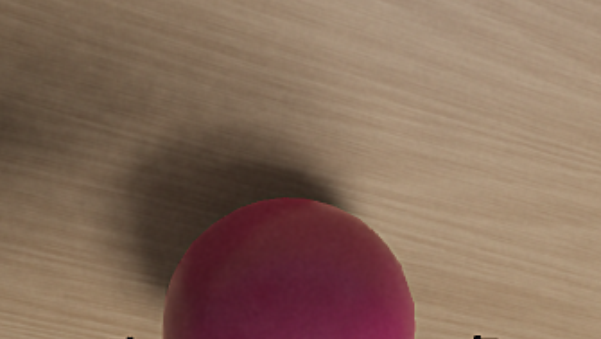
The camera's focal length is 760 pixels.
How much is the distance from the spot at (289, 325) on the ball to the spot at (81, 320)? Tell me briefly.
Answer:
9.5 cm or so.
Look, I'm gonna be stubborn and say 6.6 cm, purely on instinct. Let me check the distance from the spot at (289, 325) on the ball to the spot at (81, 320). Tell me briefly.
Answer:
9.5 cm or so.
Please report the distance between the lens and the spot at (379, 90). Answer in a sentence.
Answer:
Its depth is about 20.7 cm.
